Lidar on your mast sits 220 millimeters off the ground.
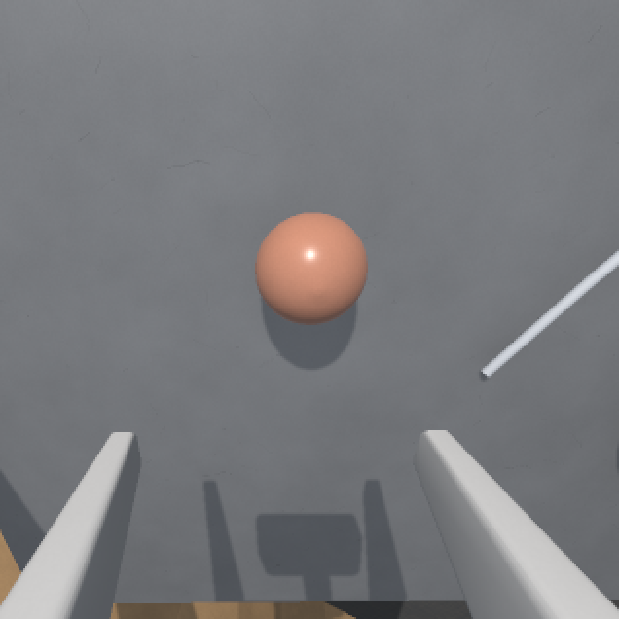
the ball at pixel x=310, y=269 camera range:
139 millimeters.
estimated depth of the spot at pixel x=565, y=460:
250 millimeters.
